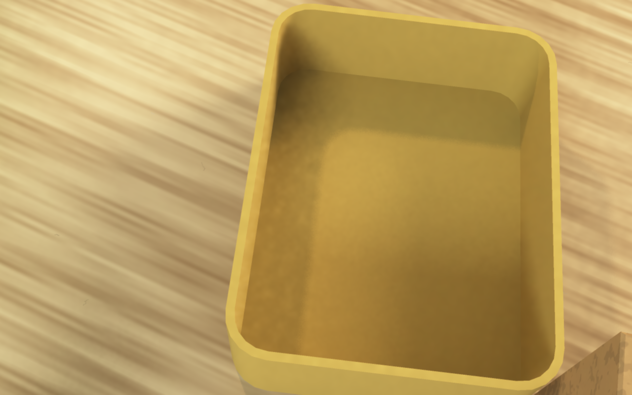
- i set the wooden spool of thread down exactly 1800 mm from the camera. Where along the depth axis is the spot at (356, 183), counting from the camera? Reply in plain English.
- Somewhere near 268 mm.
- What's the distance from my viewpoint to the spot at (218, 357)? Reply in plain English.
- Somewhere near 244 mm.
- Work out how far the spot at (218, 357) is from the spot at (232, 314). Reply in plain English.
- Around 37 mm.
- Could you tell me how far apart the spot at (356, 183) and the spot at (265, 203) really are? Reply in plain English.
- Looks like 31 mm.
